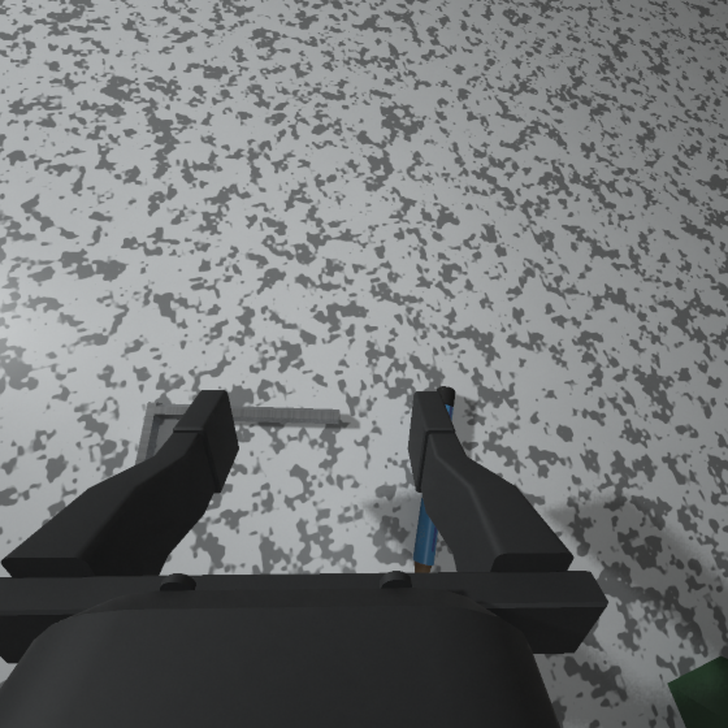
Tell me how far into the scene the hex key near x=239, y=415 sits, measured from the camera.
14.7 cm
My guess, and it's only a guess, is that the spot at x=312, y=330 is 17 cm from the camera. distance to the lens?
16.8 cm
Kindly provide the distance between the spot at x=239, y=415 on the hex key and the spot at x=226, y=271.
7.6 cm
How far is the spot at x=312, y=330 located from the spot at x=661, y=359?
19.1 cm
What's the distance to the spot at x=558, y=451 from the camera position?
16.5 cm
